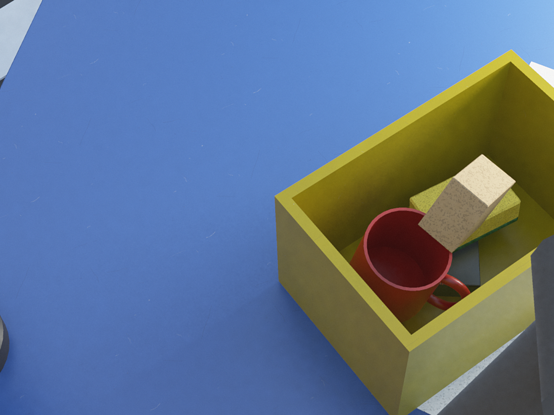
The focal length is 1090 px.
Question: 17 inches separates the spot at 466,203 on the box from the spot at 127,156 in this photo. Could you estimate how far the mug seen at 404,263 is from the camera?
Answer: 44.1 inches.

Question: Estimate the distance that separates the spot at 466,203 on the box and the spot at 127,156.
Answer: 17 inches.

